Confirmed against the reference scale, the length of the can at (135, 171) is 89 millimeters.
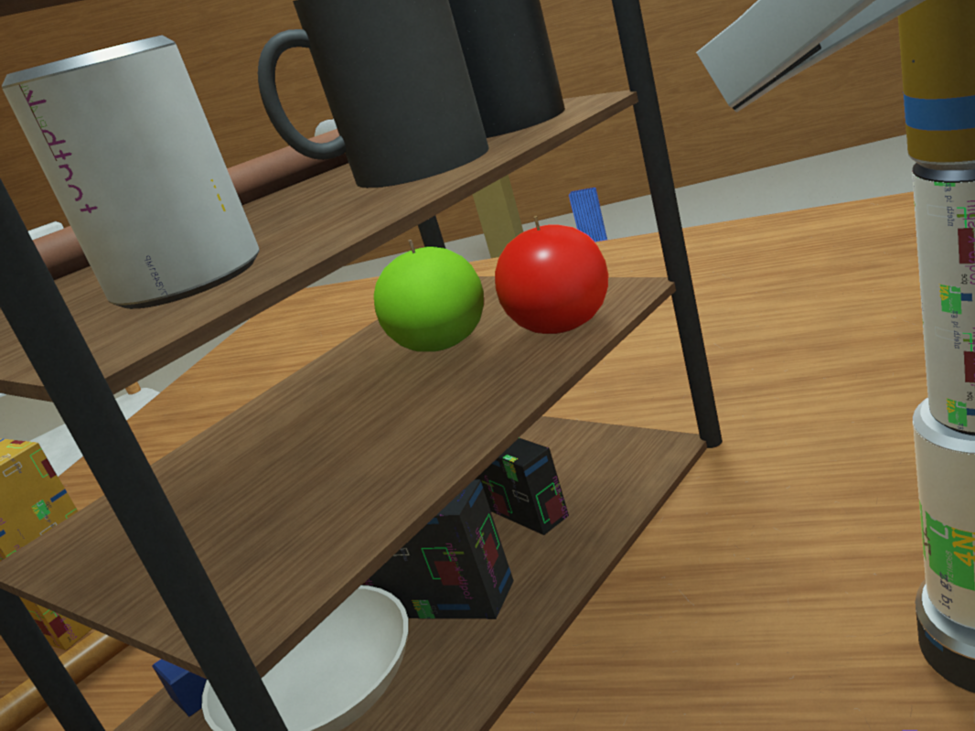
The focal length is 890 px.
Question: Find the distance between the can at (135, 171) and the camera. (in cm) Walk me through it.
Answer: True size = 8.9 cm (from the question)
Edges: (84, 54), (183, 298)
Size in the image = √((183 - 84)² + (298 - 54)²) = 263 px
Depth = focal length · true size / size in the image = 890 · 8.9 / 263 = 30.1 cm
